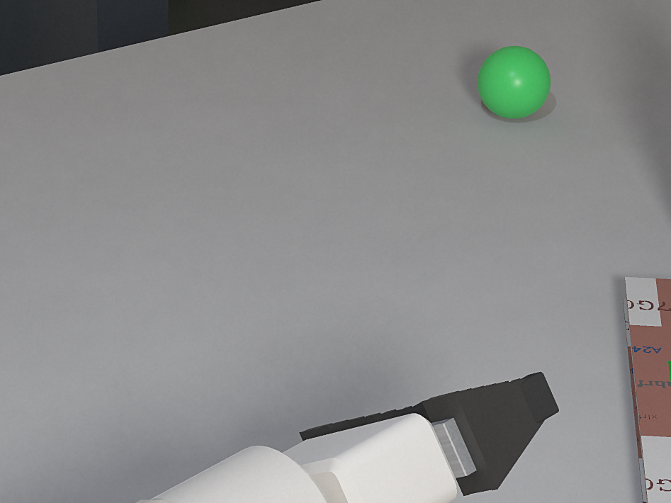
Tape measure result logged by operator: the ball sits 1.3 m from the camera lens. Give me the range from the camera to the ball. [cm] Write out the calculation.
Distance ≈ 130.0 cm (as stated)
There's nothing to calculate: the depth is 130.0 cm.
